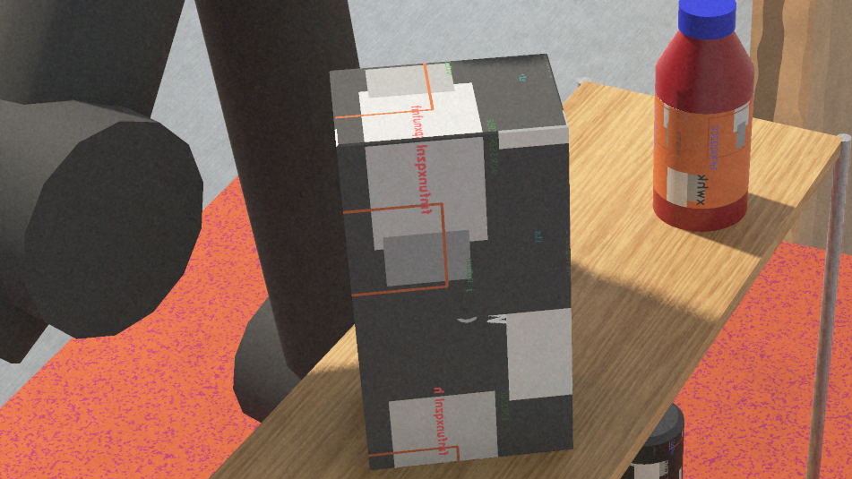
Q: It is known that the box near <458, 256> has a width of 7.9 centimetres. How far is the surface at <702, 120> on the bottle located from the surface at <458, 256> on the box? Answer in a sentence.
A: A straight line from the surface at <702, 120> on the bottle to the surface at <458, 256> on the box would be 19.1 centimetres long.
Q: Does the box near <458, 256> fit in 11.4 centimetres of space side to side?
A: yes
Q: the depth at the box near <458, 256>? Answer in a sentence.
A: The z-distance from the camera to the box near <458, 256> is 65.8 centimetres.
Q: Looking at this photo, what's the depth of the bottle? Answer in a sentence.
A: Measured from the camera, the bottle is 80.6 centimetres away.
